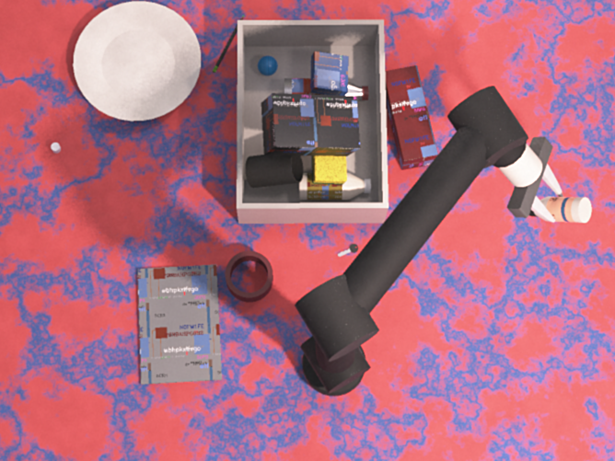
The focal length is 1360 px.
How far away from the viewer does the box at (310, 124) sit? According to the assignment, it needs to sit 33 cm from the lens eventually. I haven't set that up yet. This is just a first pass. 266 cm
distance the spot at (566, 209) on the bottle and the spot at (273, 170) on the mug 61 cm
